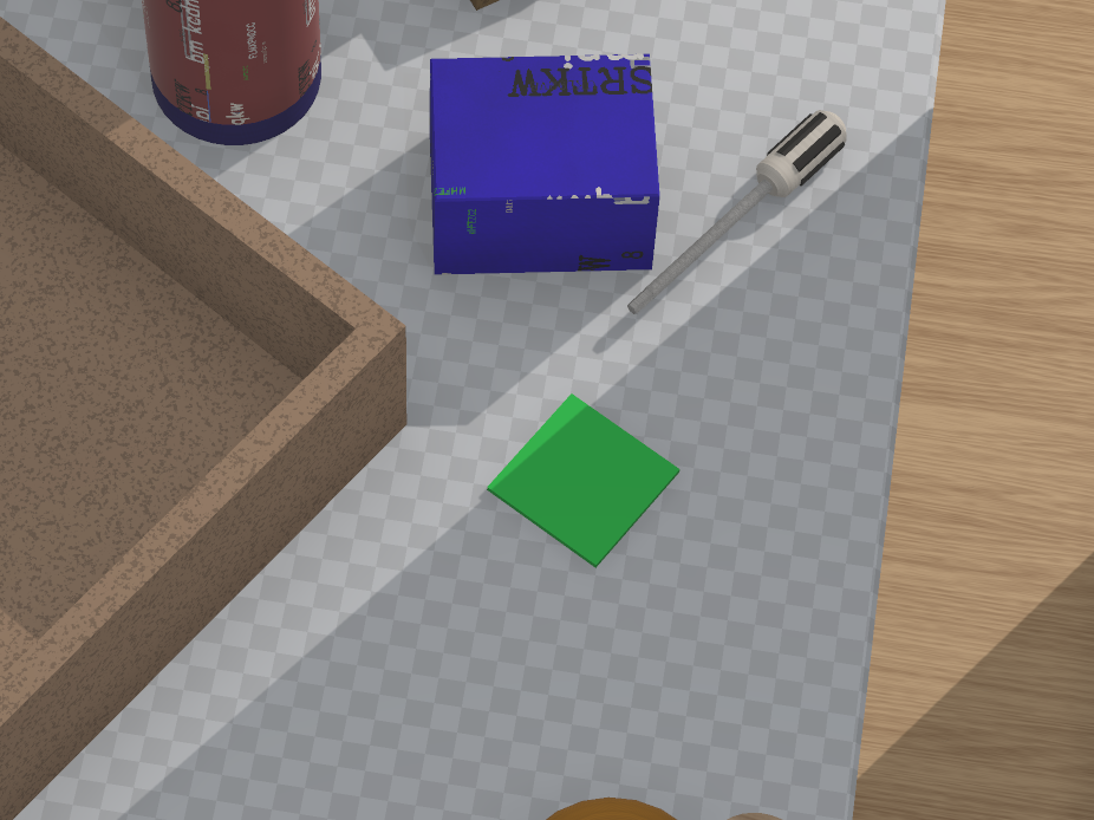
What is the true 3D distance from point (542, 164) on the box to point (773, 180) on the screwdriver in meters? around 0.1 m
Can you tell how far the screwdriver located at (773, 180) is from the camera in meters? around 1.39 m
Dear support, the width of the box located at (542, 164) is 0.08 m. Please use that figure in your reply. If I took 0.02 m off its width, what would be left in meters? 0.06 m
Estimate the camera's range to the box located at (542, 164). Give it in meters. around 1.28 m
